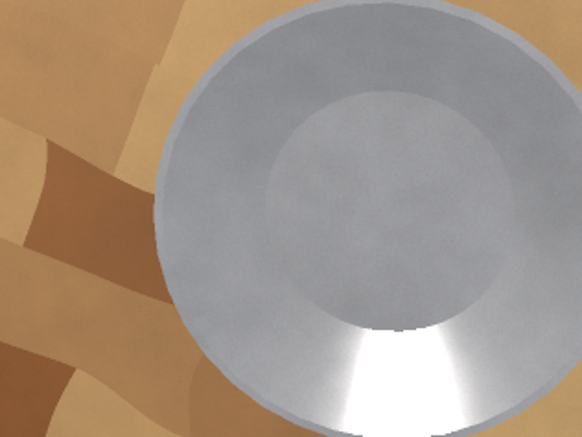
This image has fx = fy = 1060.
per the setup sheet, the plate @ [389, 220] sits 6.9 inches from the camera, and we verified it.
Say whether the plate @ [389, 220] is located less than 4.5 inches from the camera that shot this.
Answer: no
